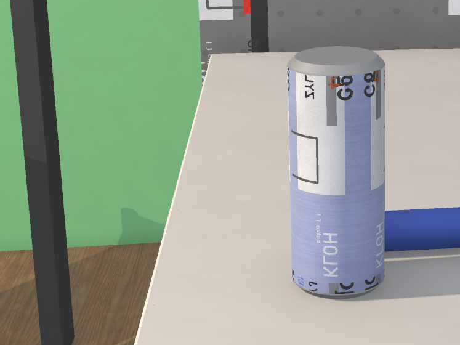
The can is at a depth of 673 mm.
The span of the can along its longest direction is 139 mm.
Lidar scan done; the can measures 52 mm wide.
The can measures 52 mm across.
